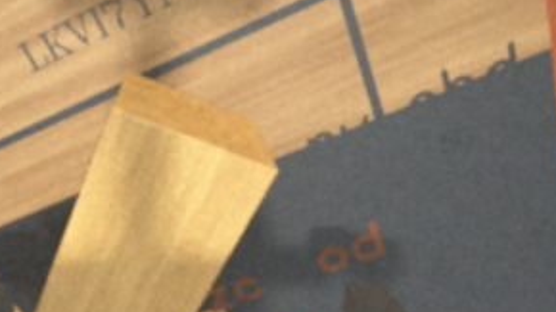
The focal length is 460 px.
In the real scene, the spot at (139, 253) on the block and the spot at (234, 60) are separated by 6 cm, point to point.
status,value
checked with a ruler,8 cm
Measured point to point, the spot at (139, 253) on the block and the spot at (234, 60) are 8 cm apart.
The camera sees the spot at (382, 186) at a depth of 21 cm.
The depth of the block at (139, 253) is 15 cm.
